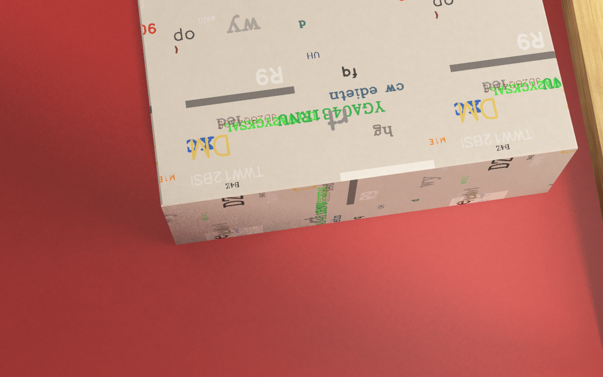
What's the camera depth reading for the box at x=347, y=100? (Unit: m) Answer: Roughly 0.451 metres
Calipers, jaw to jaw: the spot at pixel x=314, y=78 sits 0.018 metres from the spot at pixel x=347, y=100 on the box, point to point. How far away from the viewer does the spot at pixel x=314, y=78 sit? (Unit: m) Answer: Roughly 0.492 metres
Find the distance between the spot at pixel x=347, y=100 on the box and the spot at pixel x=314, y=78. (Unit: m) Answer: 0.018 metres
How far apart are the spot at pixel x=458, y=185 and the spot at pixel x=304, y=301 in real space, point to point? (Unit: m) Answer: Roughly 0.092 metres
